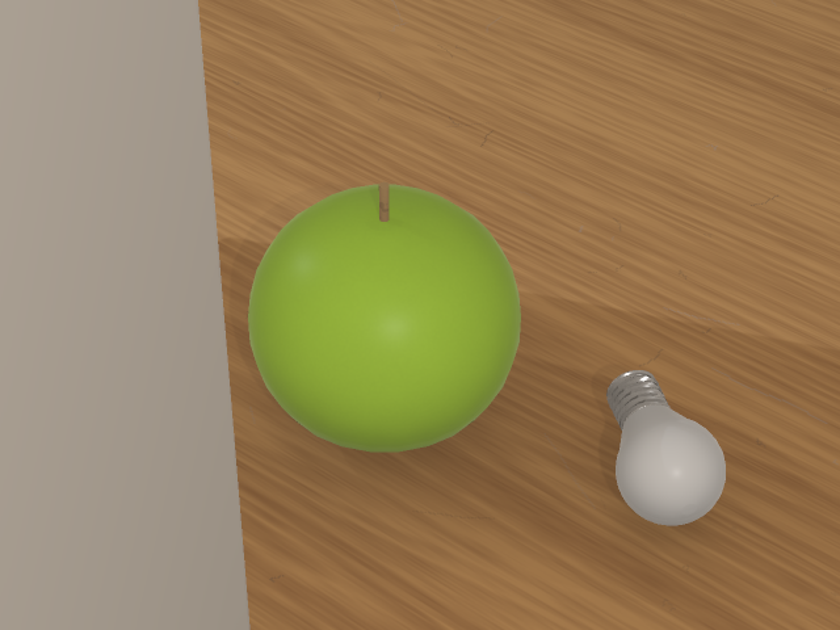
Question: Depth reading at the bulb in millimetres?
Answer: 425 mm

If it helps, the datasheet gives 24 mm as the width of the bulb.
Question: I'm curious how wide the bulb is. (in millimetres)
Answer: 24 mm

